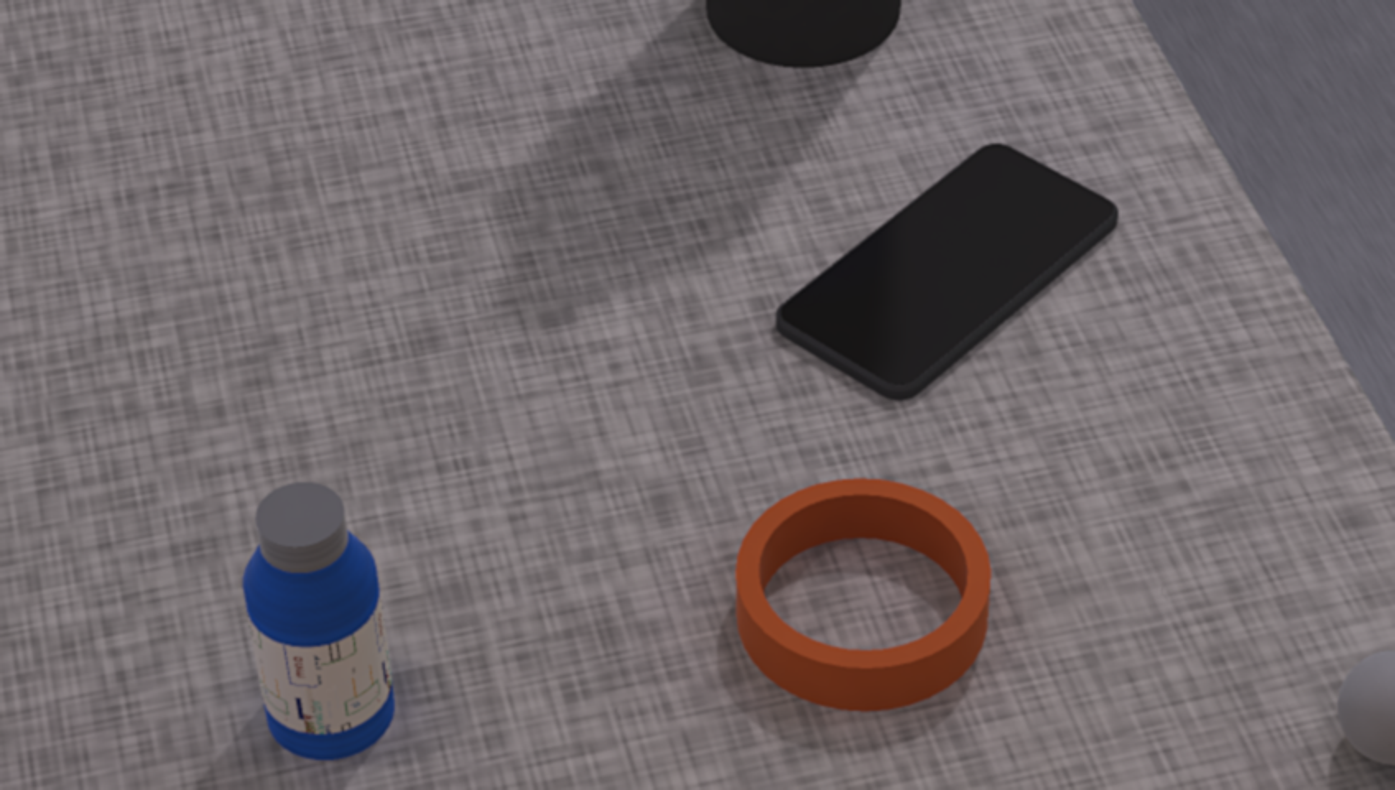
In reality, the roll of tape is 91 millimetres wide.
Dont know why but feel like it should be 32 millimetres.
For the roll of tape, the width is 91 millimetres.
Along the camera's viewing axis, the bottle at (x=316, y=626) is 1068 millimetres out.
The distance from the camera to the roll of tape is 1113 millimetres.
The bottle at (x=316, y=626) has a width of 45 millimetres.
